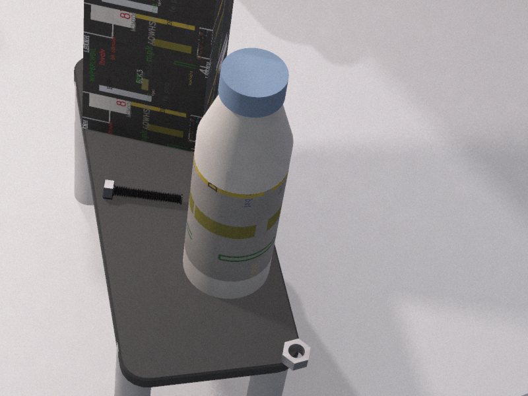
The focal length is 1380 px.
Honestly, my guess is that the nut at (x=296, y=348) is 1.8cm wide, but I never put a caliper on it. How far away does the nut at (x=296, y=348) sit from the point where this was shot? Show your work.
Actual size ≈ 1.3 cm
Endpoints: (282, 352), (308, 357)
Size in the image = √((308 - 282)² + (357 - 352)²) = 26 px
Distance = focal length · actual size / size in the image = 1380 · 1.3 / 26 = 69.0 cm
